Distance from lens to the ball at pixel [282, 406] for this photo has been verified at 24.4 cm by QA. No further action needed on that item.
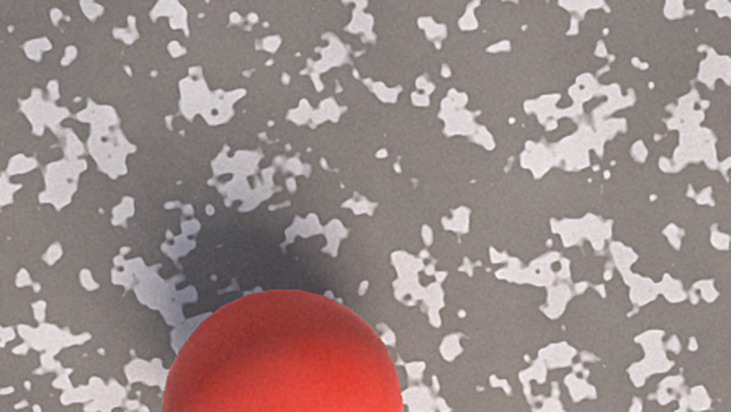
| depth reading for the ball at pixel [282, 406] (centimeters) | 24.4 |
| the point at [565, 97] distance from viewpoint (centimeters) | 32.4 |
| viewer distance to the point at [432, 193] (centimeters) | 32.7 |
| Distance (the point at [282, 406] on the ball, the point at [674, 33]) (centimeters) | 22.6 |
